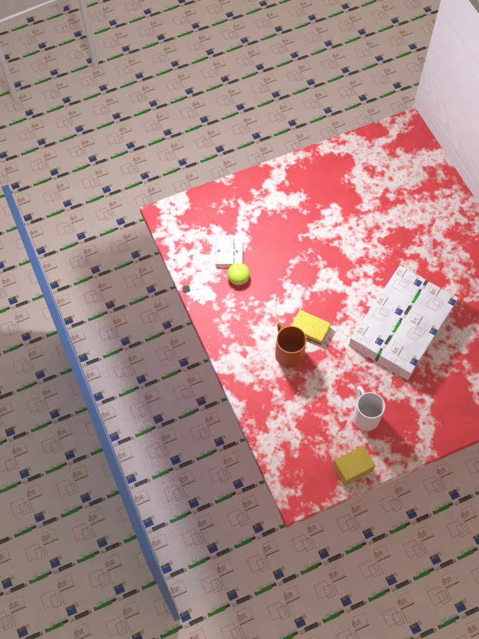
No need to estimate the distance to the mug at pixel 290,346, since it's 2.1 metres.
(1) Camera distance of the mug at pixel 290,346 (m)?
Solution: 2.1 metres.
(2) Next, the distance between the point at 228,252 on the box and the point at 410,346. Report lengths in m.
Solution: 0.49 metres.
